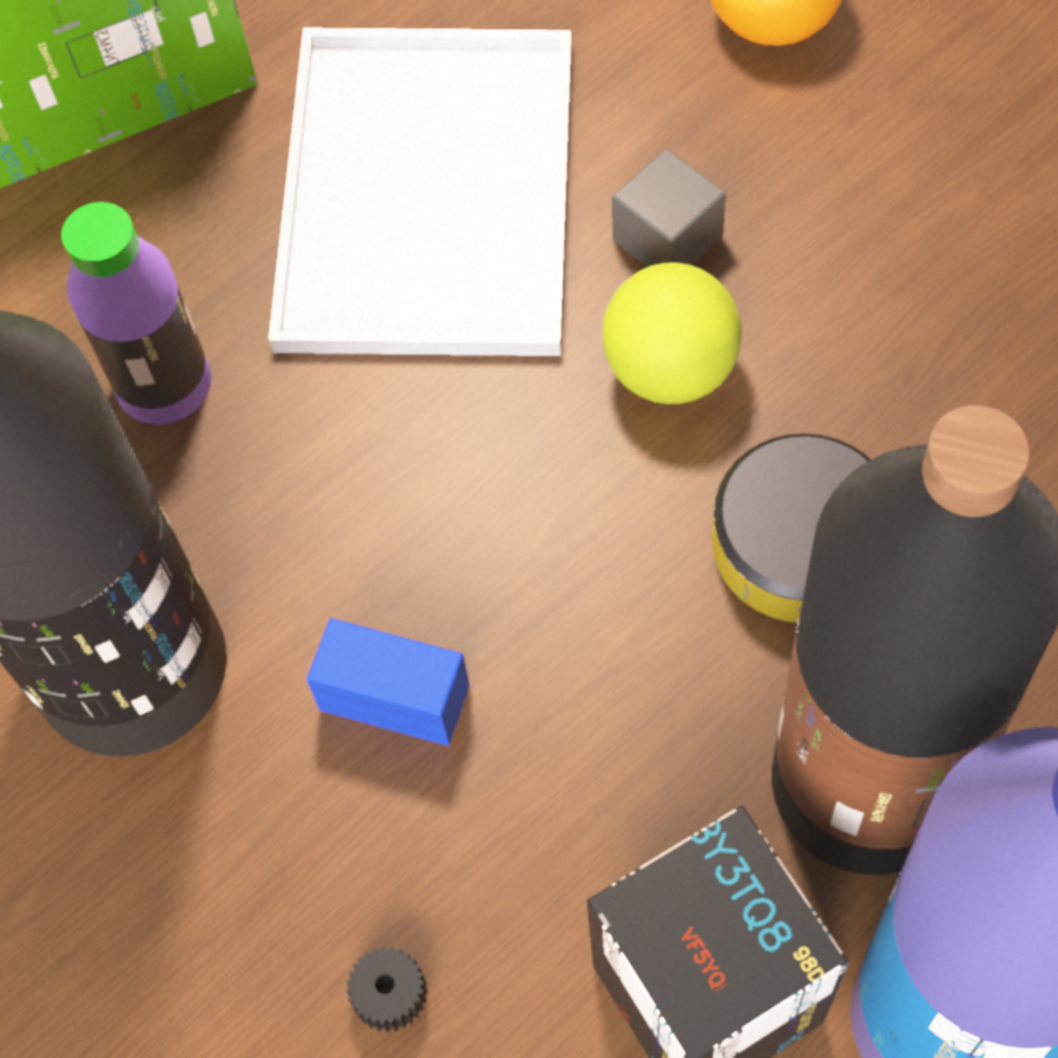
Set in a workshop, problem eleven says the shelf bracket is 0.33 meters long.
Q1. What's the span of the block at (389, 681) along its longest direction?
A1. Estimated 0.068 meters.

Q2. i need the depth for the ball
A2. About 0.894 meters from the camera.

